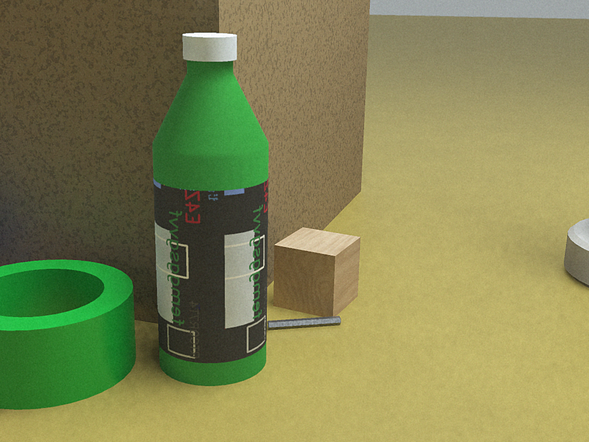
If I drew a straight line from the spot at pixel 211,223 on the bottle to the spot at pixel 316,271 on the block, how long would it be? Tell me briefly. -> Approximately 14cm.
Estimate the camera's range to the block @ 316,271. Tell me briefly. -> Around 55.8cm.
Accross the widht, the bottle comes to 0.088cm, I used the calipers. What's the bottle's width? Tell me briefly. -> That 0.088cm doesn't fit this picture. I'd estimate 6.5cm.
